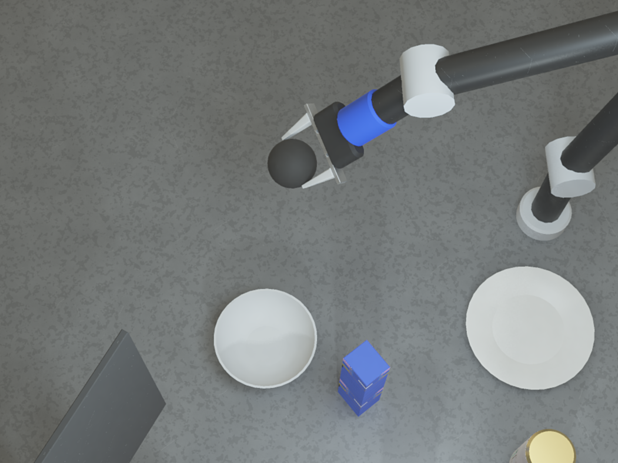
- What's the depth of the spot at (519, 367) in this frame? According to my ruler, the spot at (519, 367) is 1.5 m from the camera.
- 1.5 m.
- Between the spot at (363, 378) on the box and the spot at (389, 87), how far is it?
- 0.37 m.
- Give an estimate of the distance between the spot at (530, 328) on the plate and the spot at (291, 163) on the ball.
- 0.46 m.
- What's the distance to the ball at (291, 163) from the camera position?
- 1.35 m.
